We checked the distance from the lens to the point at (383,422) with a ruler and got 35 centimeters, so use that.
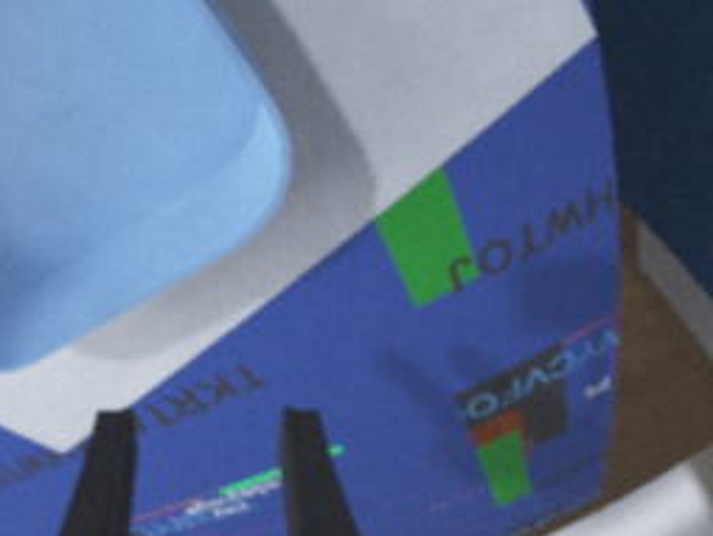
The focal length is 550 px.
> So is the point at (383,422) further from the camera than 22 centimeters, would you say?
yes
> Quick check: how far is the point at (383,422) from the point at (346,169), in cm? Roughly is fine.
19
